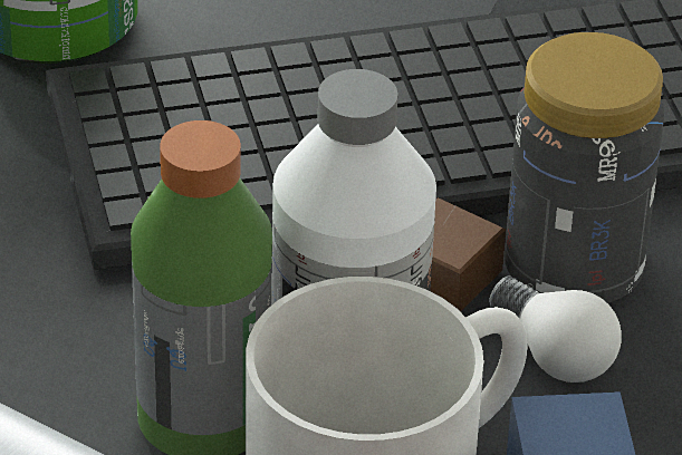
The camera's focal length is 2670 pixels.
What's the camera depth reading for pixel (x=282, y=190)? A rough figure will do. 102 centimetres.
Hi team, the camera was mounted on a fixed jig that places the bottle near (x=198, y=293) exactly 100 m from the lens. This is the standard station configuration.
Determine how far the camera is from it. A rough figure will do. It looks closer to 100 centimetres, so I'd double-check that 100 m.
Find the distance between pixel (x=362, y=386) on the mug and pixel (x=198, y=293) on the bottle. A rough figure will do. 9 centimetres.
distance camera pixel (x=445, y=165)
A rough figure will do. 118 centimetres.
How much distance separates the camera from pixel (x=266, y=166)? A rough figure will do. 118 centimetres.
